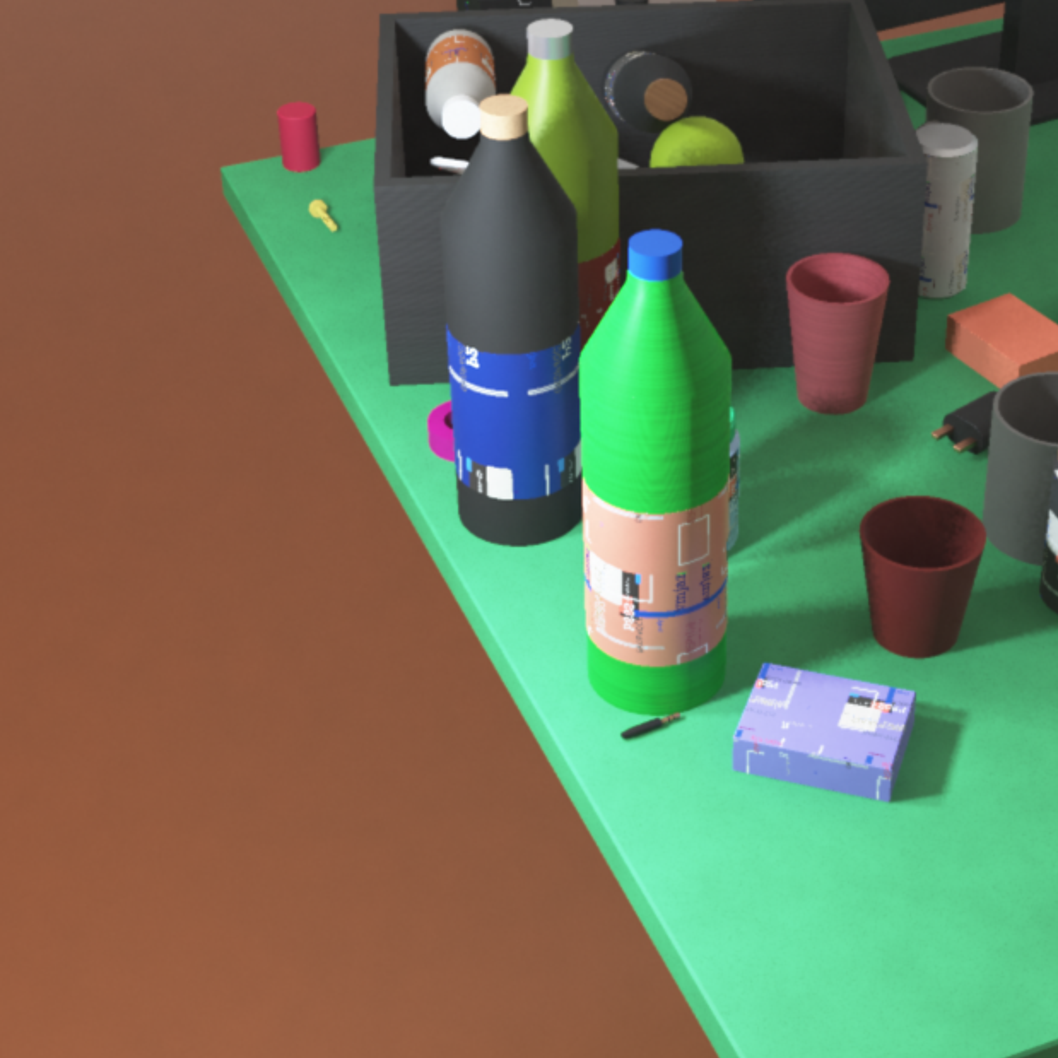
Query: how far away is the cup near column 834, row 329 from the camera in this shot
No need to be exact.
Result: 1.7m
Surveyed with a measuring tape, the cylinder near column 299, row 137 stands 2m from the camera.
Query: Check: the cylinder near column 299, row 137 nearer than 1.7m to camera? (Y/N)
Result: N
